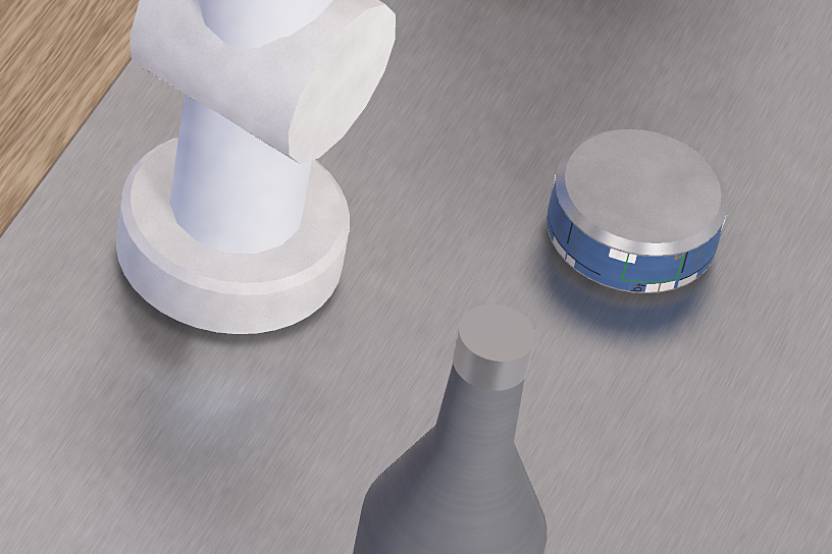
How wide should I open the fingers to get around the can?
Around 0.08 metres across.
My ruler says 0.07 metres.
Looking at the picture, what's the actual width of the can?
0.07 metres wide.
